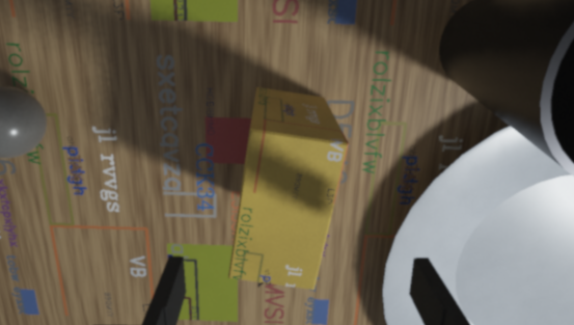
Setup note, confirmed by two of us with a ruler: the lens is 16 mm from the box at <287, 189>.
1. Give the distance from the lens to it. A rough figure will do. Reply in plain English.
It looks closer to 16cm, so I'd double-check that 16 mm.
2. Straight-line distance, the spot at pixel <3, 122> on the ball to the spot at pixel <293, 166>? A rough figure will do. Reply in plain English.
Somewhere around 15cm.
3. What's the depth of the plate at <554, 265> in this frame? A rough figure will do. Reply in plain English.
Looks like 28cm.
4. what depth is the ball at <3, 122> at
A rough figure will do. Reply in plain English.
Estimated at 19cm.
